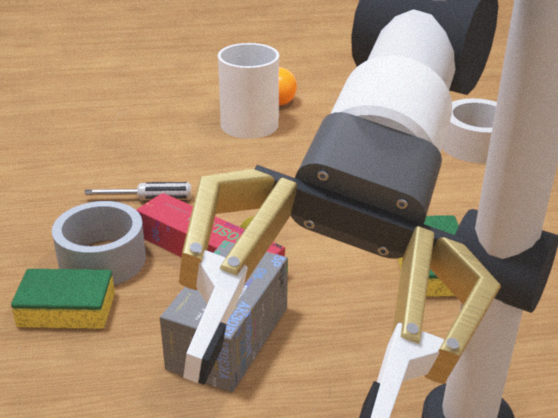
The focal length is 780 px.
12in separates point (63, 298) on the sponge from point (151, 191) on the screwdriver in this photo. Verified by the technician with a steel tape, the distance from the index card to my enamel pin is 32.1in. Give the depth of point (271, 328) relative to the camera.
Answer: ~41.3in
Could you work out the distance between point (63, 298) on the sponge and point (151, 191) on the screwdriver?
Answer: 12in
